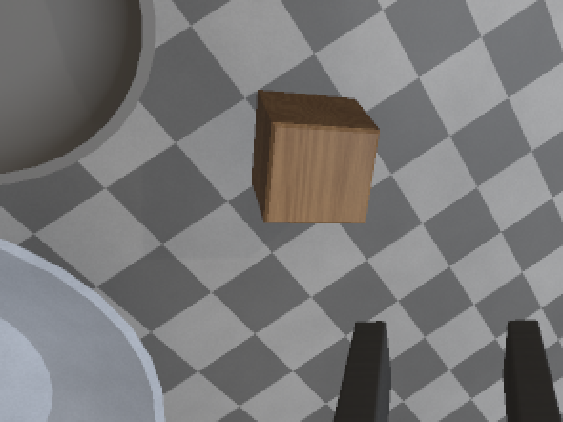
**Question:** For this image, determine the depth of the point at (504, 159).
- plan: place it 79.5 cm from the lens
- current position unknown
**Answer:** 23.3 cm

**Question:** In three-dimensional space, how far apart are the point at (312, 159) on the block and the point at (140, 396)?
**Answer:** 10.3 cm

